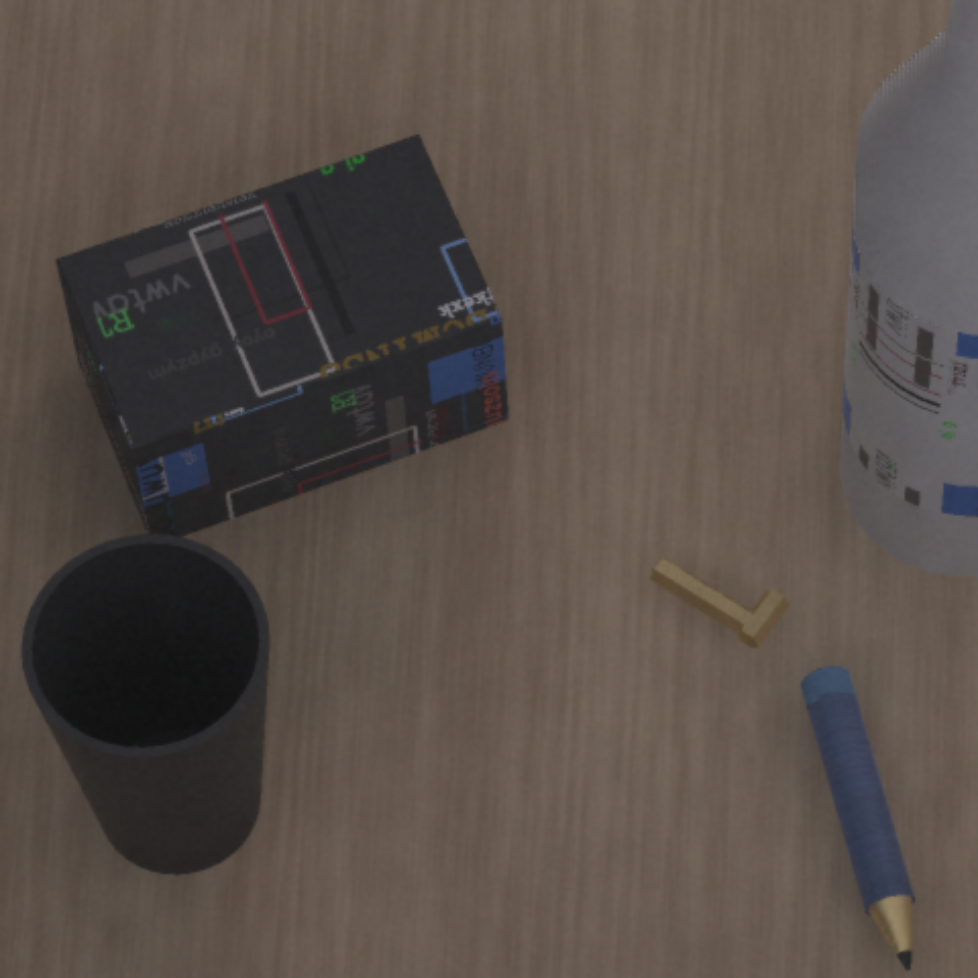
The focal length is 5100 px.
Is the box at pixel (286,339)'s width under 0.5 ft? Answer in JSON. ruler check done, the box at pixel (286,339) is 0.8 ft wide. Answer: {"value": false}
